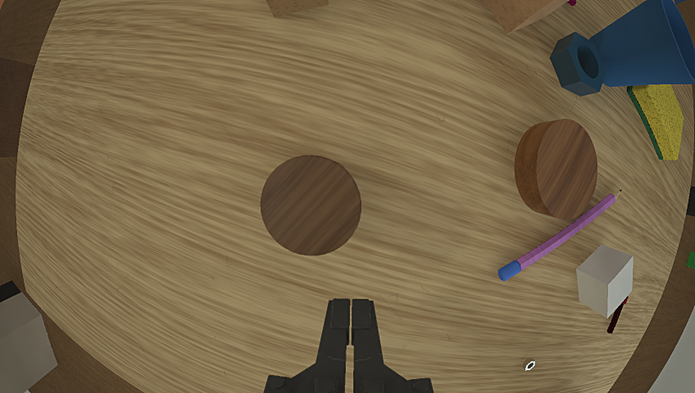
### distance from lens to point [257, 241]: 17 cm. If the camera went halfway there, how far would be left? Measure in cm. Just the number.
8.5

